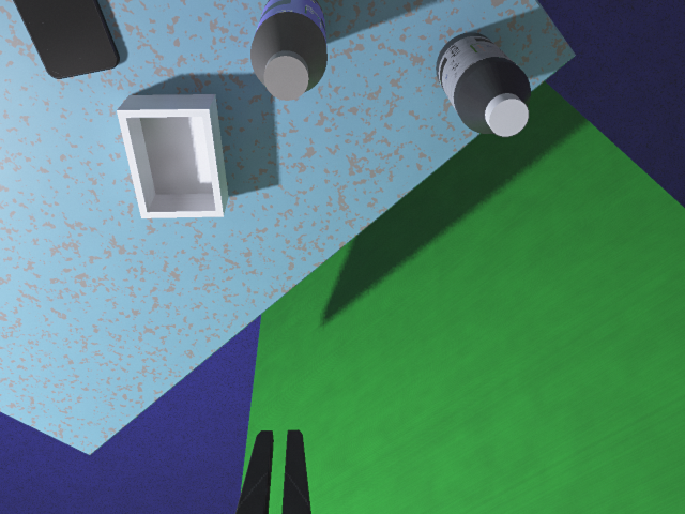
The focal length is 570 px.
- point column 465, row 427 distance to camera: 765 millimeters
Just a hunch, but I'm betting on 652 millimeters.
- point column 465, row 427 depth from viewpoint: 765 millimeters
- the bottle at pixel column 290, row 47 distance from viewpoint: 391 millimeters
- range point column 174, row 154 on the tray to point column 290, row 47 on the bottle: 244 millimeters
